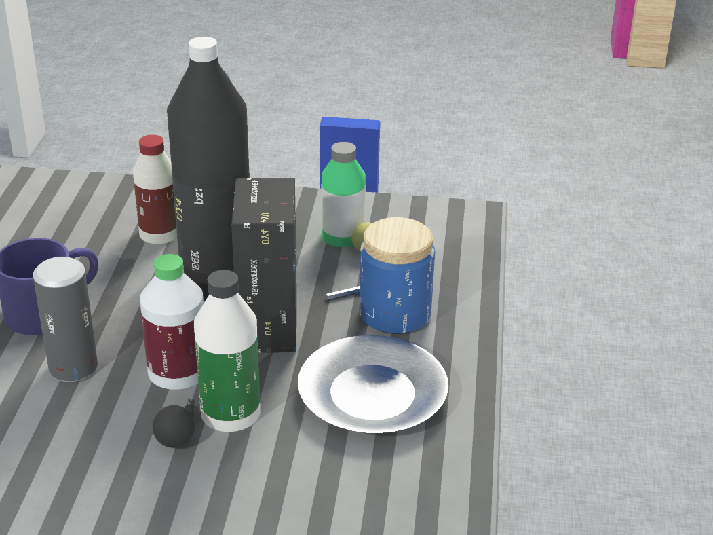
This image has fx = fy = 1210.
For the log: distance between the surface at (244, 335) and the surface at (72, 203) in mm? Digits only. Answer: 522
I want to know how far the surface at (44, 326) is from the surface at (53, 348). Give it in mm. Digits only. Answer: 27
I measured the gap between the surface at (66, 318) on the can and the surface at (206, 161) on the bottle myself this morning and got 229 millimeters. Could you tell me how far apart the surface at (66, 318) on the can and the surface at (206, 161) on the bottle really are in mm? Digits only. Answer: 229
